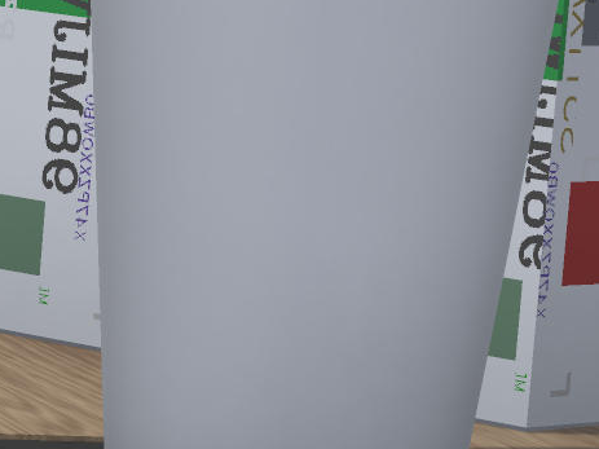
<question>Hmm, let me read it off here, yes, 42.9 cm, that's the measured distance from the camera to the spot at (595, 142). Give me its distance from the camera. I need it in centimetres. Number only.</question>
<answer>42.9</answer>
